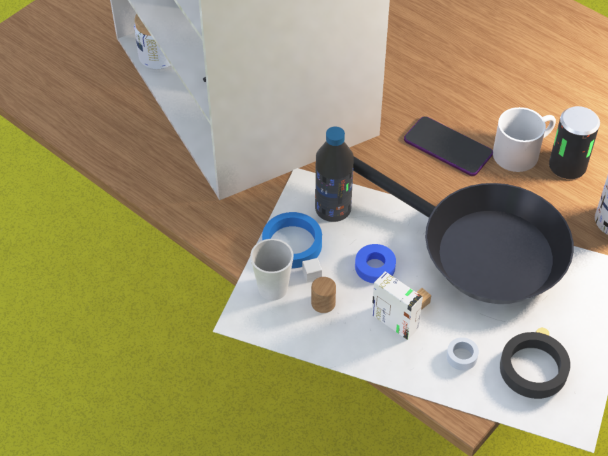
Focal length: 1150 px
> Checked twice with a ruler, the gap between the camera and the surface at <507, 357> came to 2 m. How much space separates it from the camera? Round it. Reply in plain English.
The camera is 2 m from the surface at <507, 357>.
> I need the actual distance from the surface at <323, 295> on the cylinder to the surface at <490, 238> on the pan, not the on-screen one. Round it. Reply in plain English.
0.4 m
